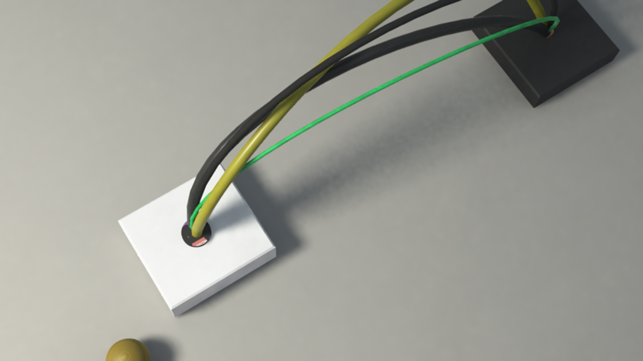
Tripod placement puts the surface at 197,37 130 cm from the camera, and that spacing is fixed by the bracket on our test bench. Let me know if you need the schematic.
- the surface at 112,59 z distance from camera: 128.2 cm
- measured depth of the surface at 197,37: 130 cm
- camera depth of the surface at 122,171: 122.1 cm
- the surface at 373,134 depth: 125.4 cm
